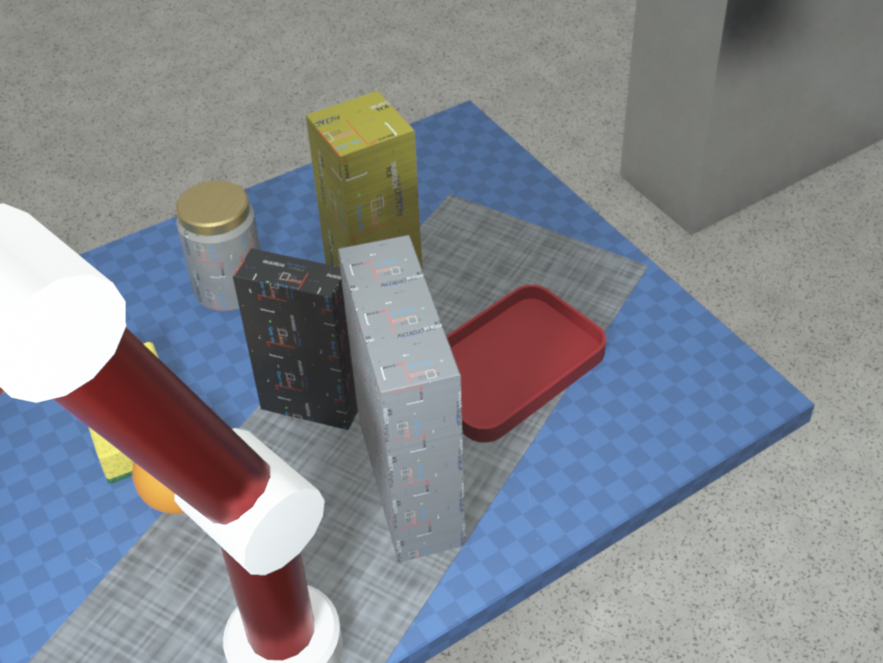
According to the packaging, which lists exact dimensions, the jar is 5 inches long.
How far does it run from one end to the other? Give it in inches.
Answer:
5
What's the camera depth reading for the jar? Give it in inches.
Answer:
43.6
